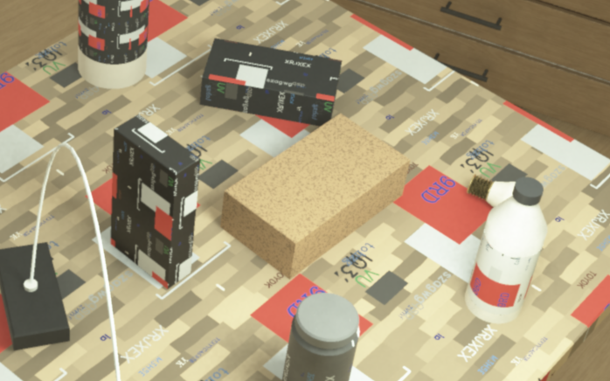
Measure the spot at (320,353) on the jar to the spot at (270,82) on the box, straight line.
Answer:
Approximately 0.5 meters.
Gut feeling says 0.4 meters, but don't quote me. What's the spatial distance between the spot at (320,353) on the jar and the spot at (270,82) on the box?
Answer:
0.5 meters or so.
